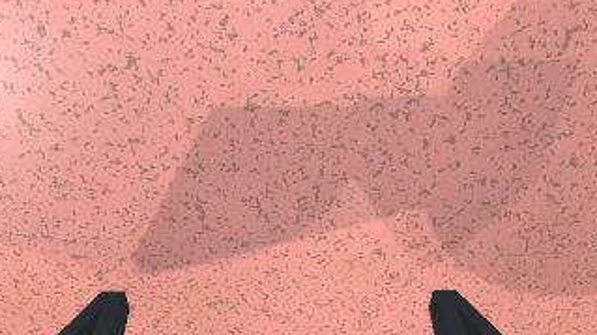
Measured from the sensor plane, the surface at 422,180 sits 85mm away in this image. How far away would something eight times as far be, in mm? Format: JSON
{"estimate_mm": 680}
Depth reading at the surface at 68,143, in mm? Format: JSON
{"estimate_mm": 78}
